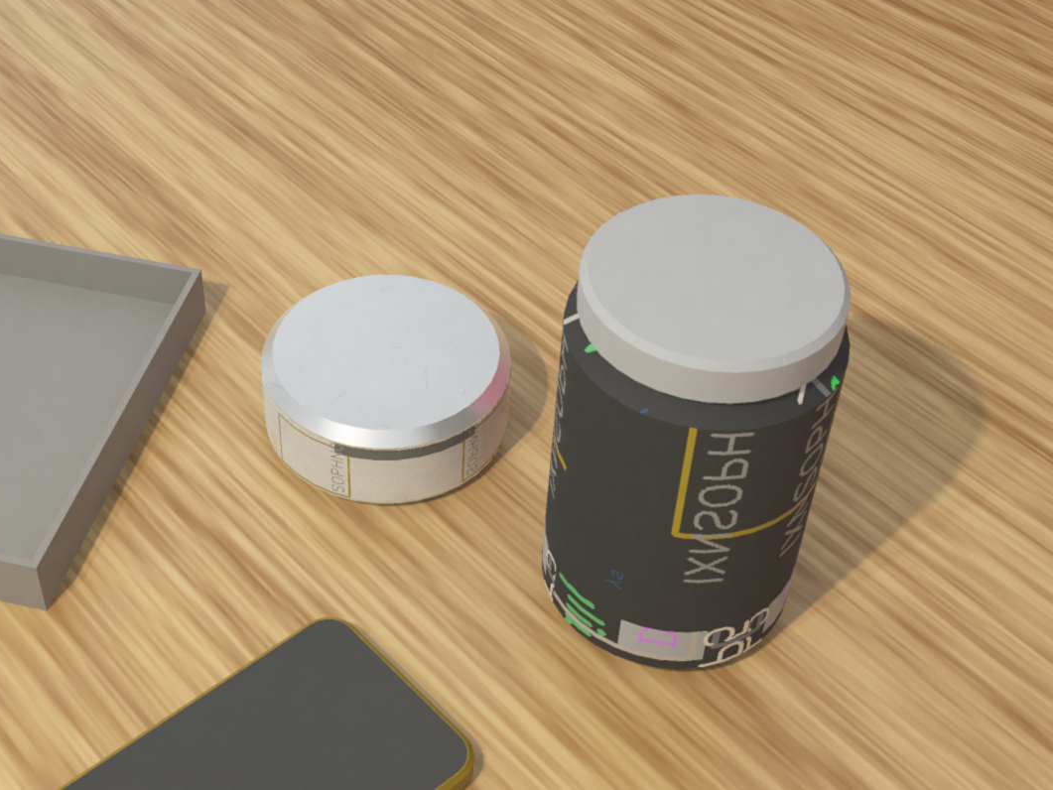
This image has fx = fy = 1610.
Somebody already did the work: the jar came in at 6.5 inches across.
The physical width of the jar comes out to 6.5 inches.
